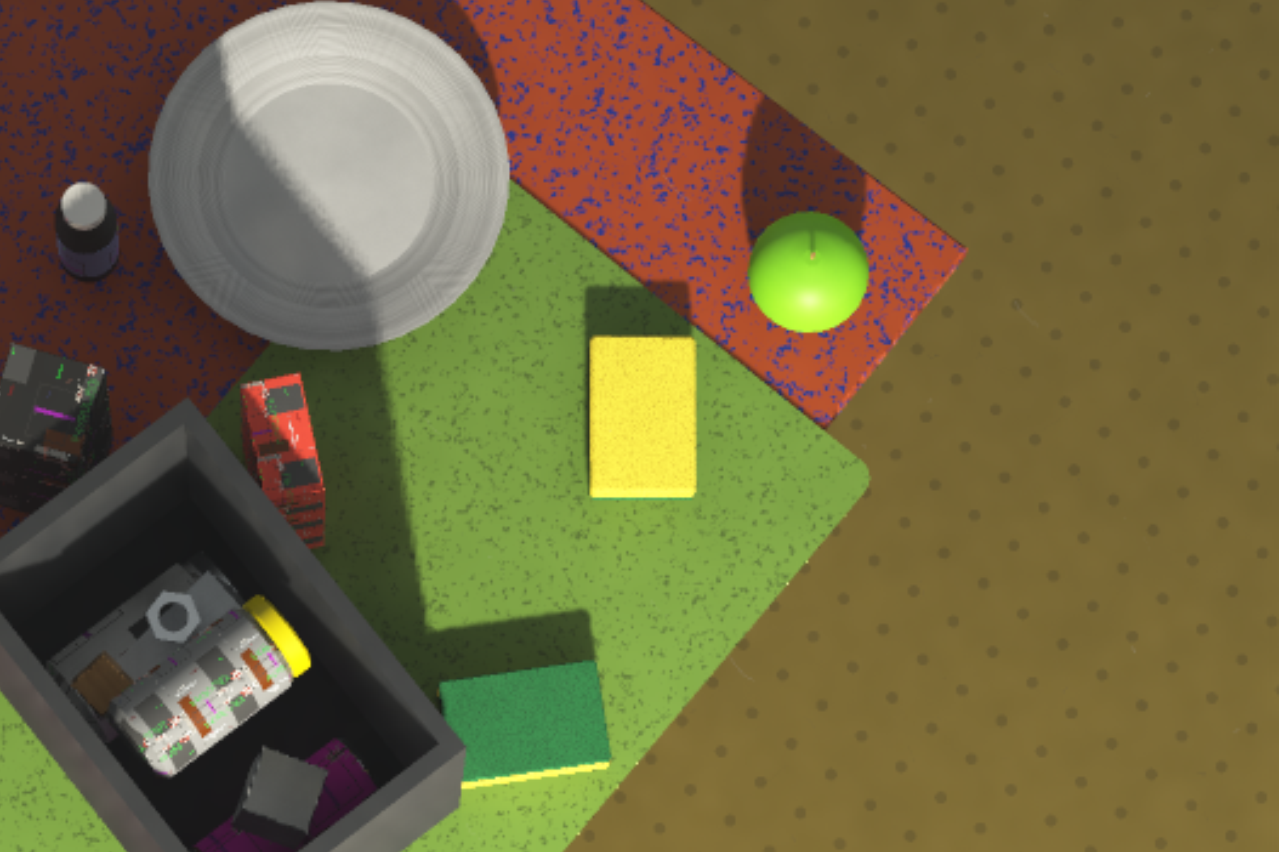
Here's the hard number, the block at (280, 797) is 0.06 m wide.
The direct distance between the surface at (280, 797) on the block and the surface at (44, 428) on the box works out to 0.36 m.
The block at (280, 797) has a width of 0.06 m.
